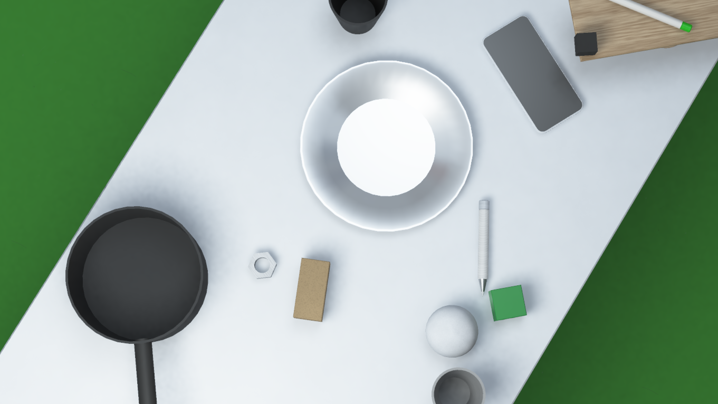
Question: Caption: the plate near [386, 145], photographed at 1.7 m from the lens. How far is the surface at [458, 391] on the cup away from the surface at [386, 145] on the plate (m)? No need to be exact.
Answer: 0.3

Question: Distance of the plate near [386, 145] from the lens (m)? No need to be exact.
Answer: 1.7

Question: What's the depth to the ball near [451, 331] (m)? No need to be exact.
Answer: 1.6

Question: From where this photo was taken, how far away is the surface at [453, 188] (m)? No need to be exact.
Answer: 1.7

